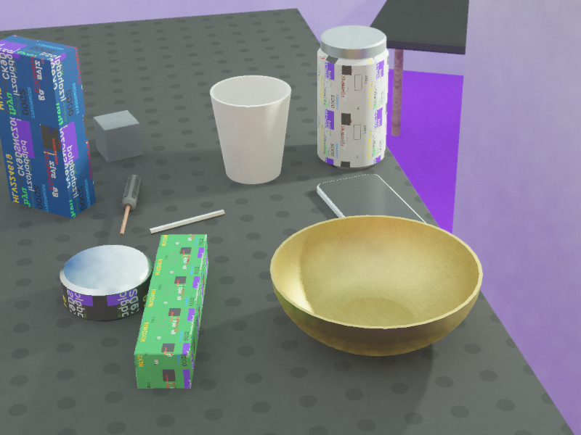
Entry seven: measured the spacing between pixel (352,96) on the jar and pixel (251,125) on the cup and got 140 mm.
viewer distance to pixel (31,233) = 1289 mm
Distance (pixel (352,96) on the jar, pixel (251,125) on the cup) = 140 mm
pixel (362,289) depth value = 1157 mm
